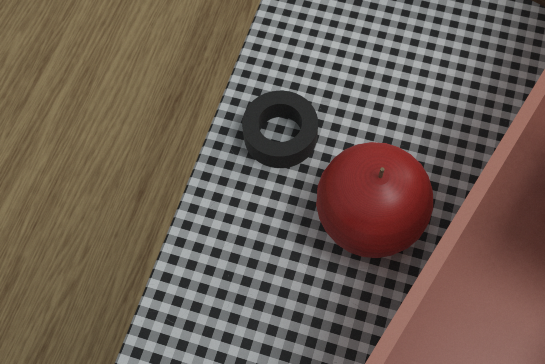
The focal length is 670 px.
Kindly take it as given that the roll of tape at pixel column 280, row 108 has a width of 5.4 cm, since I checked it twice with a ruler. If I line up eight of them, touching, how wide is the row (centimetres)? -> 43.2 cm.
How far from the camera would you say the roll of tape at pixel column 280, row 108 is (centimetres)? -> 50.1 cm.
